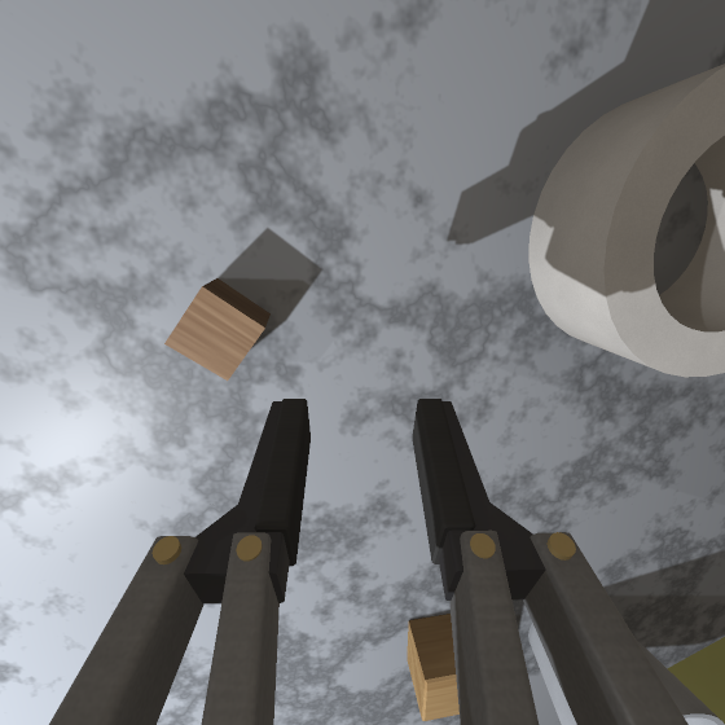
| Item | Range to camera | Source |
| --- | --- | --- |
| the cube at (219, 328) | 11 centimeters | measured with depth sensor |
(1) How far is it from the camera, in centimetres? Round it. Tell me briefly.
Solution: Based on your figure, 11 centimeters.
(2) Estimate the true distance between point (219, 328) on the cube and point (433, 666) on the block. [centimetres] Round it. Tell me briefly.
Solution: Straight line: 18 centimeters.
